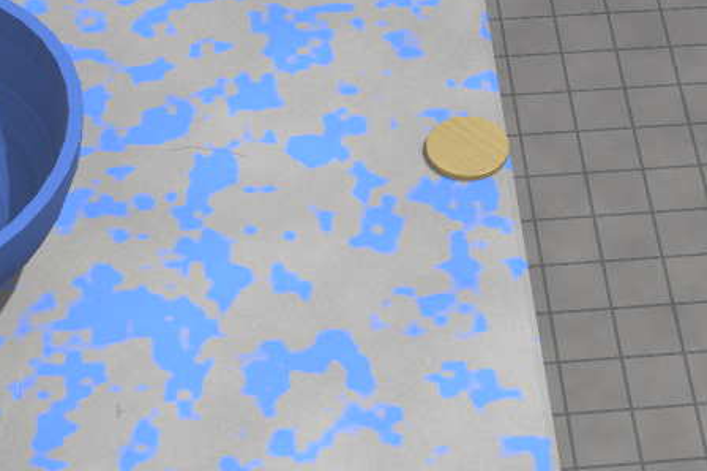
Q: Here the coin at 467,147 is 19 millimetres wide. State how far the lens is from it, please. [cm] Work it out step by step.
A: True size ≈ 1.9 cm (as stated)
Opposite edges: (426, 147), (508, 147)
Size in pixels = 508 − 426 = 82 px
Focal length ≈ 2020 px
Depth = focal length × true size / size in pixels = 2020 × 1.9 / 82 = 46.8 cm
